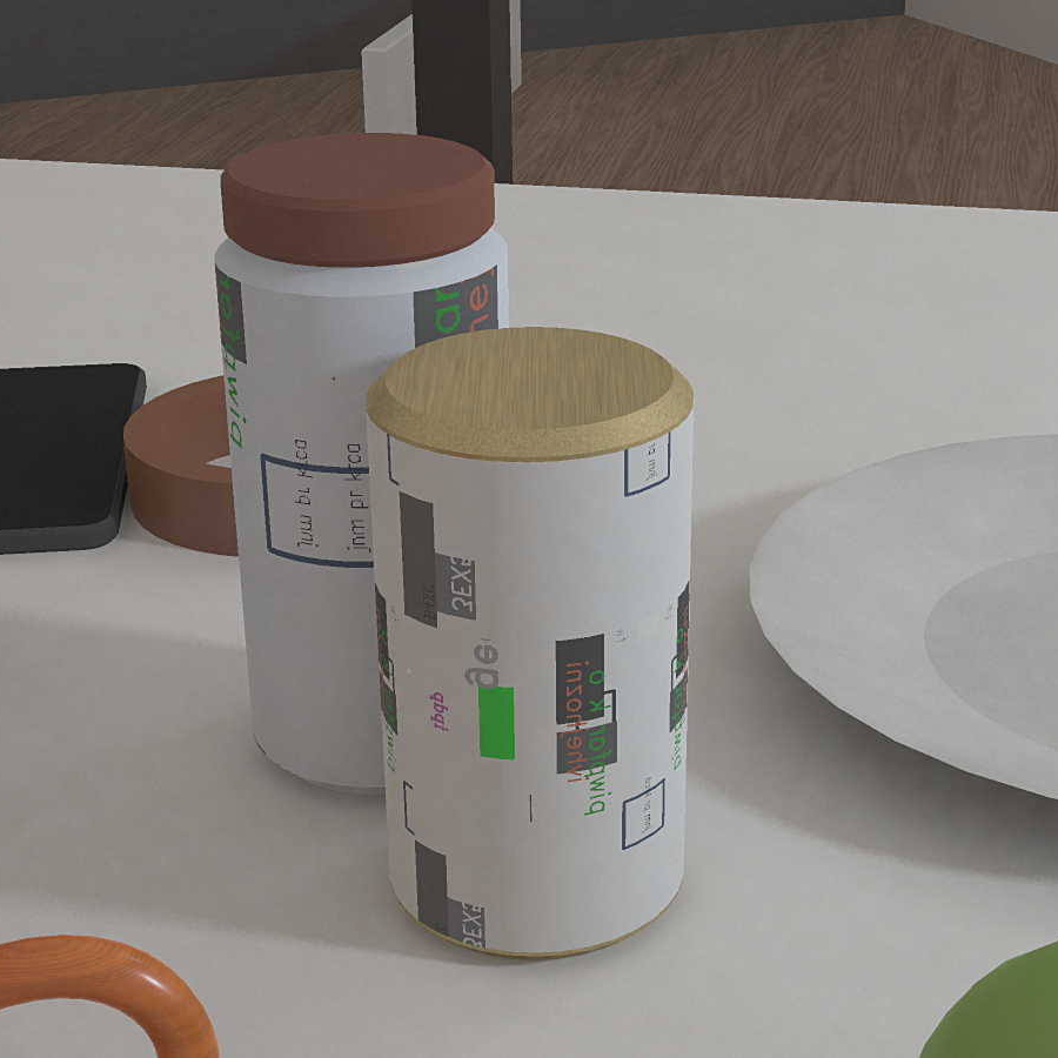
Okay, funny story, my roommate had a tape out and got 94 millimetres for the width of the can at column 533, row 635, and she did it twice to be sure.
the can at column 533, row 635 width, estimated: 94 millimetres
